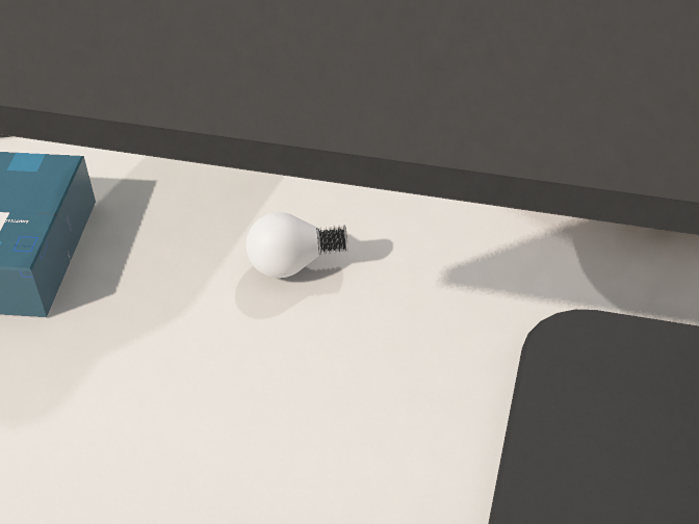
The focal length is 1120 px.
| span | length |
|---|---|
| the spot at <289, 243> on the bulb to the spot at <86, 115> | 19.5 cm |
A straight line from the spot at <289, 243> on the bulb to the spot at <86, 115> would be 19.5 cm long.
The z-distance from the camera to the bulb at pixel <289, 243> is 56.9 cm.
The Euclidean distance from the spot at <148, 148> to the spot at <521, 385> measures 21.8 cm.
